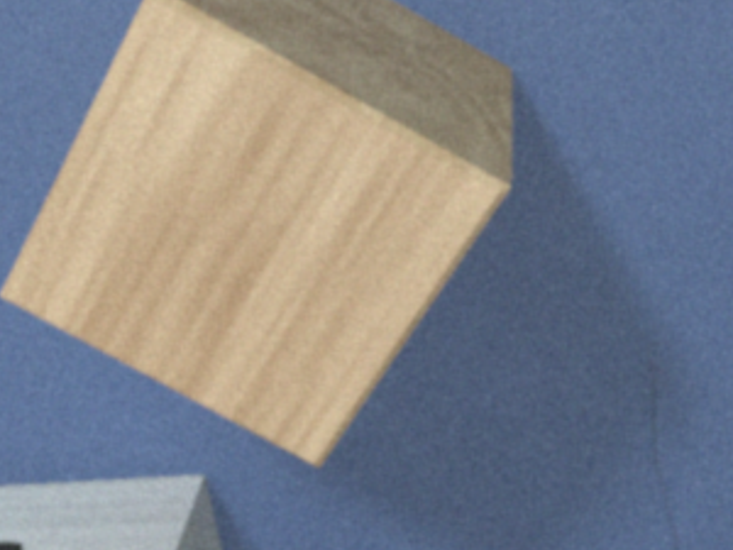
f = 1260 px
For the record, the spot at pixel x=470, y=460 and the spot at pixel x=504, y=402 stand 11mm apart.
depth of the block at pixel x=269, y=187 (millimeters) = 122
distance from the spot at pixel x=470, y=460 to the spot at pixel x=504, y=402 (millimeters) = 11
